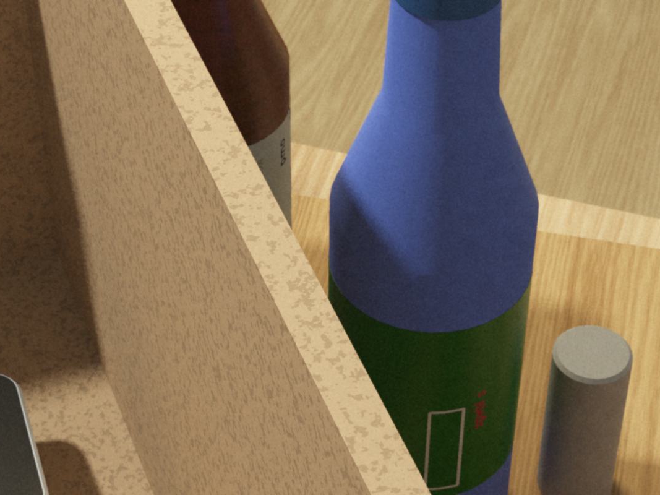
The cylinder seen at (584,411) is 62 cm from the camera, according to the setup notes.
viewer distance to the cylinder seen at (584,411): 62 cm
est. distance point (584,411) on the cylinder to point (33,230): 22.7 cm
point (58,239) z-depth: 72.6 cm
